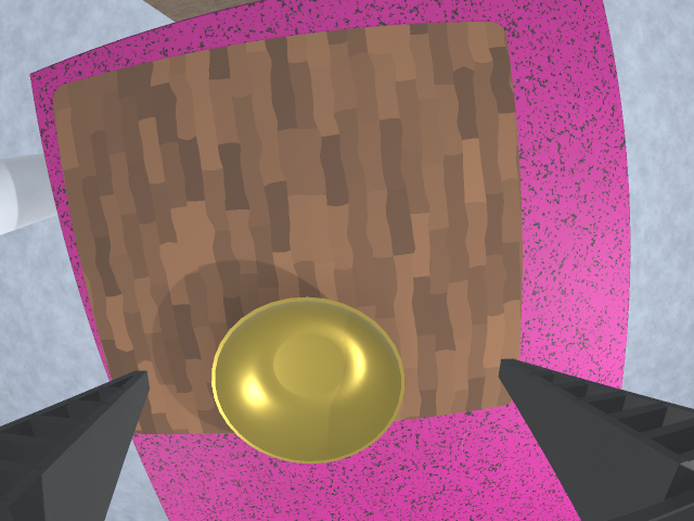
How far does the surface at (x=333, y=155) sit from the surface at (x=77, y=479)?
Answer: My estimate is 13.3 in.
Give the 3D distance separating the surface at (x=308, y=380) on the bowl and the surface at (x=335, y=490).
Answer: 5.7 in
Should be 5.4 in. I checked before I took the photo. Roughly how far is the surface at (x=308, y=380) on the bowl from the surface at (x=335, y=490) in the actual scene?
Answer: I'll go with the given 5.4 in.
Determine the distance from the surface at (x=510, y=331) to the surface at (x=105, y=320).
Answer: Straight line: 14.4 in.
